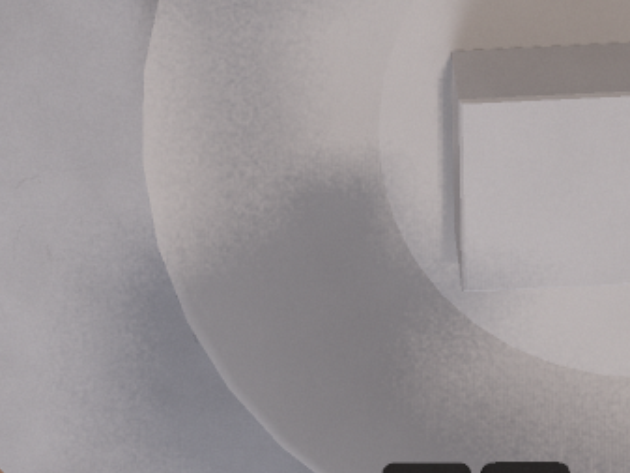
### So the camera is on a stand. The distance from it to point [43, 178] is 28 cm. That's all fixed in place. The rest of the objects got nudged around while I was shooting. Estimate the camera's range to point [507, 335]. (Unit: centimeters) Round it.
29 cm

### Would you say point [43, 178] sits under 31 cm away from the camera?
yep

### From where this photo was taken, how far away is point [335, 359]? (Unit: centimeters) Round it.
29 cm

